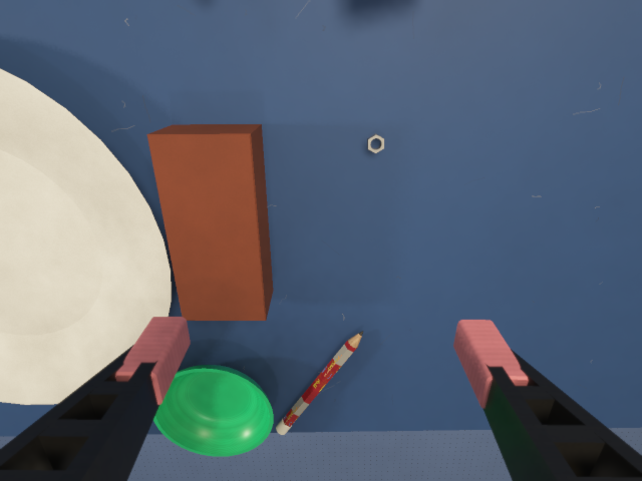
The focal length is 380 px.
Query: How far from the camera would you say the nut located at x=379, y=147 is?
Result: About 23.1 cm
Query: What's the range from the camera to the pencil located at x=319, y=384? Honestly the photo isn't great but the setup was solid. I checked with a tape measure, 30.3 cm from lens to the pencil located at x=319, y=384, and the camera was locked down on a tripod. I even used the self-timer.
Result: 30.3 cm
